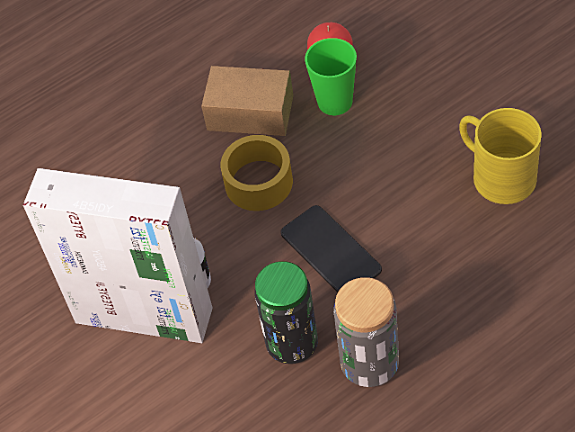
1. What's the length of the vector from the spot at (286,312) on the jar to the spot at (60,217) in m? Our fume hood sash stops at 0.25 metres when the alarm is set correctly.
0.29
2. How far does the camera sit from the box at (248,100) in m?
1.92
